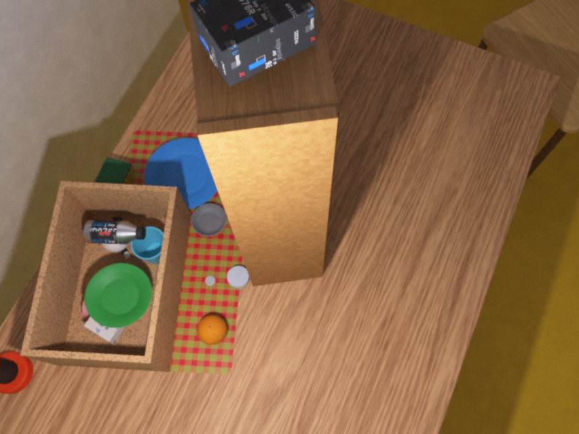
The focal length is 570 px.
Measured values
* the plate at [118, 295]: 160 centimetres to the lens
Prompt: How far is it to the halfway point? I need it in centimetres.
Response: 80 cm

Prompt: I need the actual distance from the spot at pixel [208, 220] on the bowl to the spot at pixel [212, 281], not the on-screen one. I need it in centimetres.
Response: 20 cm

